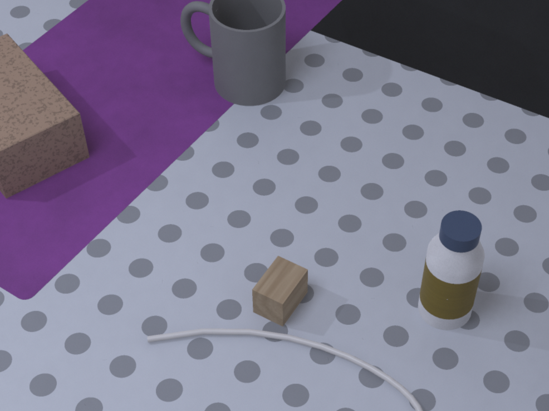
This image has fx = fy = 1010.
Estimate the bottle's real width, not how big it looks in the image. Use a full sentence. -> The true width of the bottle is 42 mm.
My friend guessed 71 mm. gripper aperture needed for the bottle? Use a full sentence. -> The width of the bottle is 42 mm.
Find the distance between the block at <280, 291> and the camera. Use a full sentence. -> The block at <280, 291> is at a depth of 793 mm.
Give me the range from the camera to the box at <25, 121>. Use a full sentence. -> Measured from the camera, the box at <25, 121> is 869 mm away.
